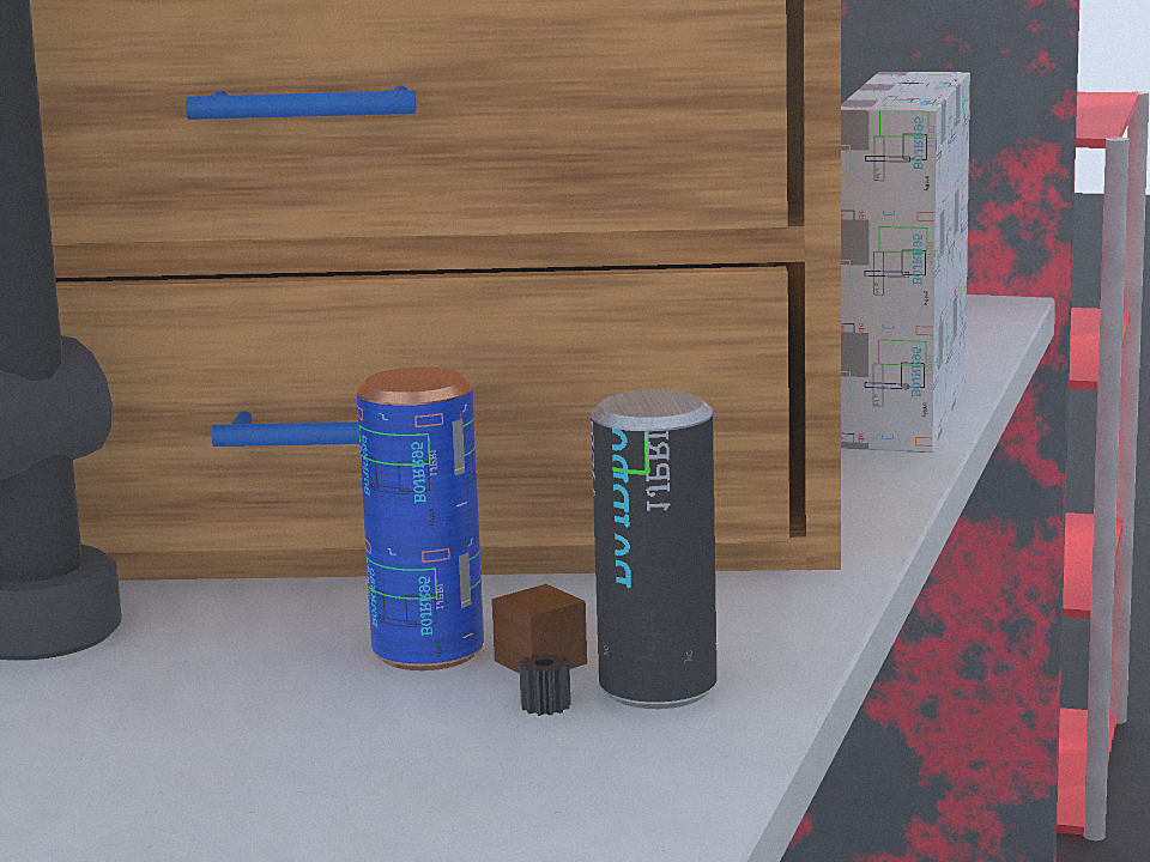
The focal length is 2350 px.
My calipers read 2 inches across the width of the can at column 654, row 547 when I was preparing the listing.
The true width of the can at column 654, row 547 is 2 inches.
